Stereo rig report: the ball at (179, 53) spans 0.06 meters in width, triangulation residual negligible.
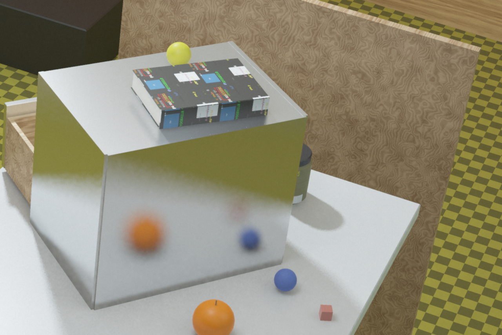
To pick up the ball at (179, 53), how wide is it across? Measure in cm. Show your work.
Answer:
True span ~ 6.0 cm, as given
There's nothing to calculate: the width is 6.0 cm.
